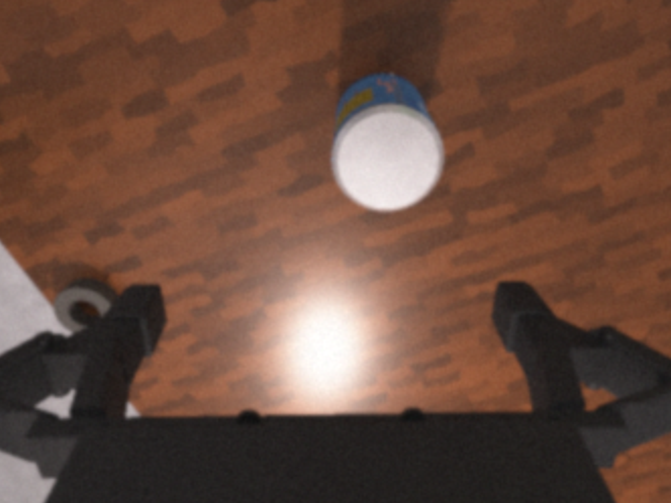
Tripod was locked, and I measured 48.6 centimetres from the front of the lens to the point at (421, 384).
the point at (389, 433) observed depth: 8.5 centimetres
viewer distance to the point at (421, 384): 48.6 centimetres
